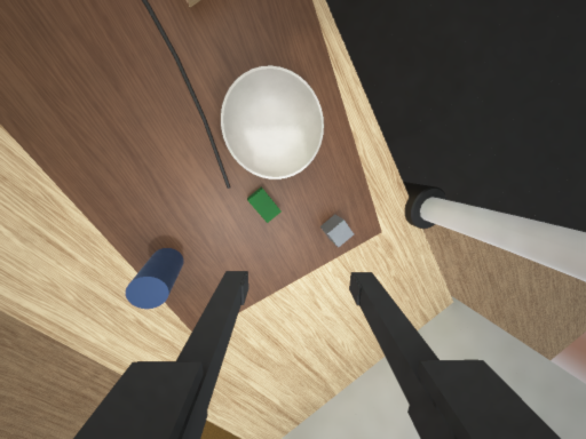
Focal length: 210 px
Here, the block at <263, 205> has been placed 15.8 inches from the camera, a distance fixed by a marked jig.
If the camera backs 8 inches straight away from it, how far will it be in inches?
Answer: 23.8 inches
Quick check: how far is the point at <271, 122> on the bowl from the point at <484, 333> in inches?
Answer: roughly 30.8 inches
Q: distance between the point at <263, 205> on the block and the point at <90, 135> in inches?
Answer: roughly 11.4 inches
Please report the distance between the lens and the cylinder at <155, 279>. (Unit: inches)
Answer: roughly 12.3 inches
